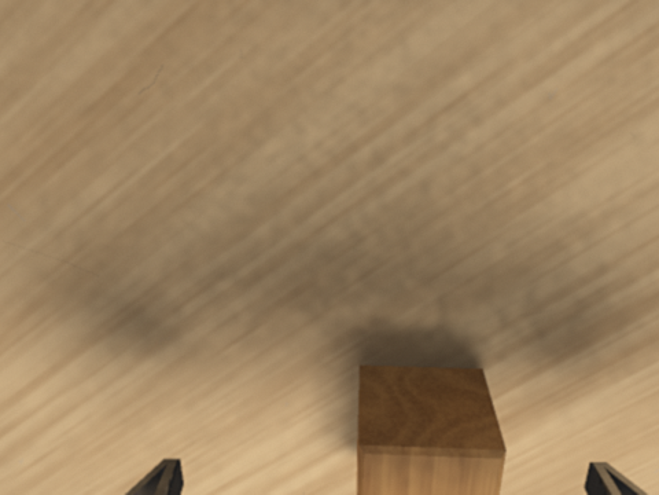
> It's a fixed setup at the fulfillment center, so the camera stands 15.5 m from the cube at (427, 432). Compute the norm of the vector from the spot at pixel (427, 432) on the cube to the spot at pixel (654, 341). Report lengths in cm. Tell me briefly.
Somewhere around 7.1 centimetres.
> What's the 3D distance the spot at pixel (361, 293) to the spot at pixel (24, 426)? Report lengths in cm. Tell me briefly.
Somewhere around 11.7 centimetres.
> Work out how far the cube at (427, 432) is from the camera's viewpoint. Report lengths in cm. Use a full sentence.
It looks closer to 15.5 centimetres, so I'd double-check that 15.5 m.
